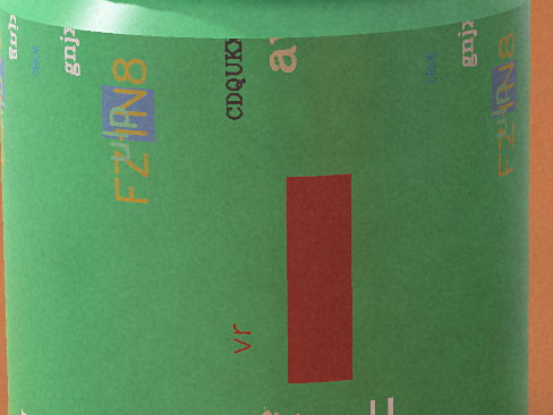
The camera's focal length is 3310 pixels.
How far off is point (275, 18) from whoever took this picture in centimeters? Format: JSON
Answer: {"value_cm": 47.2}
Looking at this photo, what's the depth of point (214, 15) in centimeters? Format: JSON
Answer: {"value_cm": 47.3}
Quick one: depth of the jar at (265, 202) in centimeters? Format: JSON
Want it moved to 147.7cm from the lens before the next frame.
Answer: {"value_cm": 47.5}
